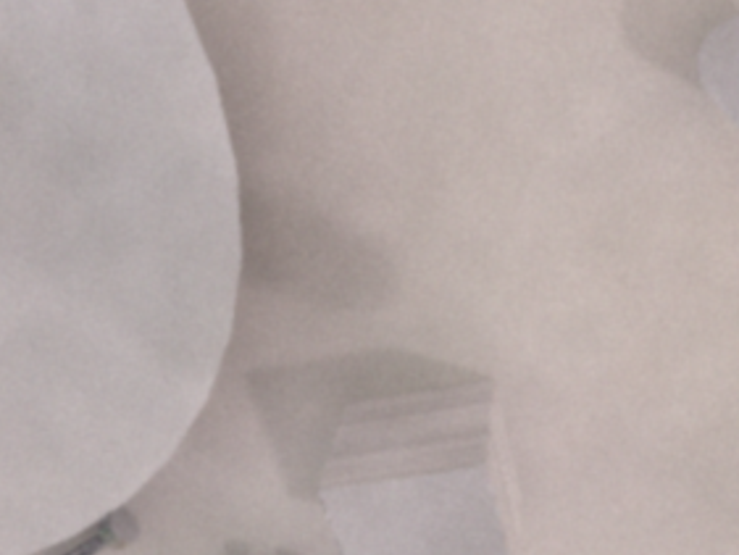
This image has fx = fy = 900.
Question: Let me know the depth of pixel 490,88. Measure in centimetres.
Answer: 18.5 cm.

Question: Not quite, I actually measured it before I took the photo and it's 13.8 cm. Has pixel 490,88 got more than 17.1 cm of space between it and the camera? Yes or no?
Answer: No.

